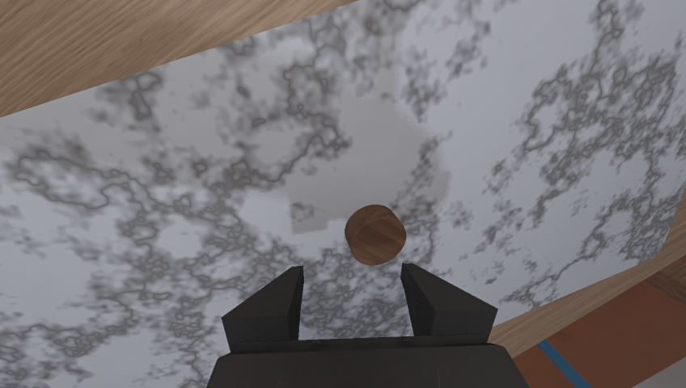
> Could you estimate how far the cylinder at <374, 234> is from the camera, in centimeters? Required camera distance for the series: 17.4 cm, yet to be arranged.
20.2
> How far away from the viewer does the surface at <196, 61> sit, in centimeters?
14.8
